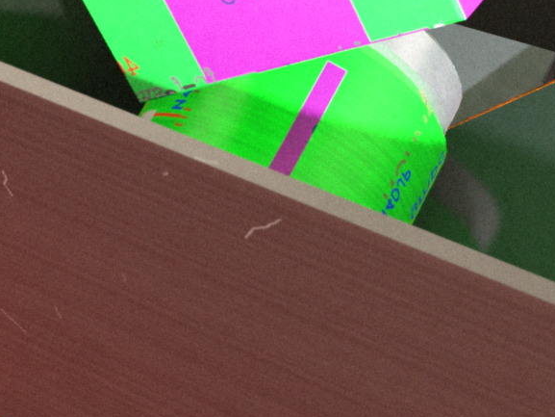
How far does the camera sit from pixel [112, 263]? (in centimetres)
32.2
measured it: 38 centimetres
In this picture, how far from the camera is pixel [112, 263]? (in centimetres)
38
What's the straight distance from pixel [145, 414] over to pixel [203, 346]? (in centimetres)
6.4
